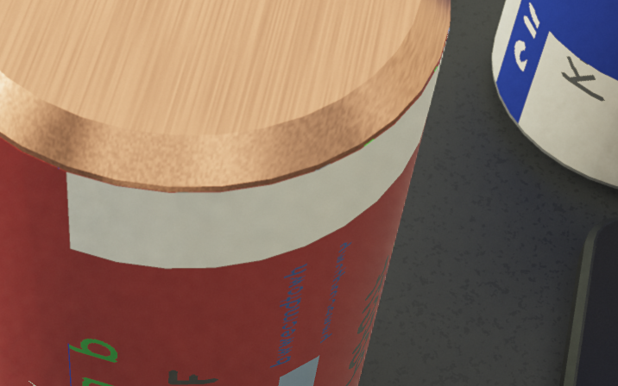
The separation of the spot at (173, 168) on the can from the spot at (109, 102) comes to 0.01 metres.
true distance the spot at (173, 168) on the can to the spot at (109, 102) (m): 0.01
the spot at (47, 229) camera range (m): 0.165
